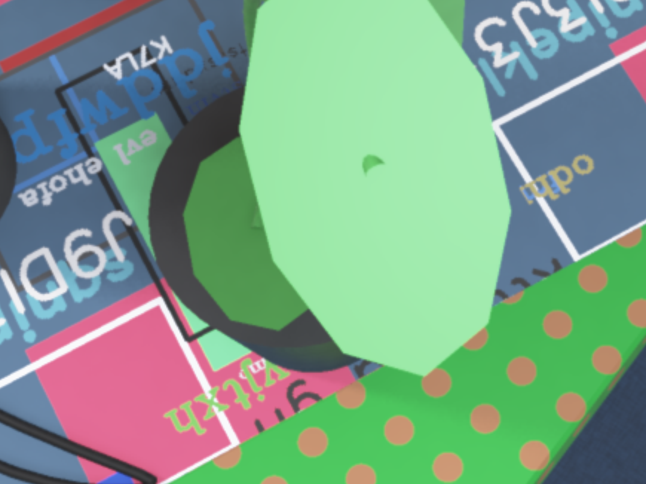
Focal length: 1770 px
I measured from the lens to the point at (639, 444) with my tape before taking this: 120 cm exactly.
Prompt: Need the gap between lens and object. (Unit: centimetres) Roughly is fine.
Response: The camera is 120 cm from the point at (639, 444).

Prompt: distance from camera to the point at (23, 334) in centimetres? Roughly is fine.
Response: Depth: 55 cm.

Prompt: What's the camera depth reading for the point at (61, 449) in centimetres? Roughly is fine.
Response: The camera is 53 cm from the point at (61, 449).

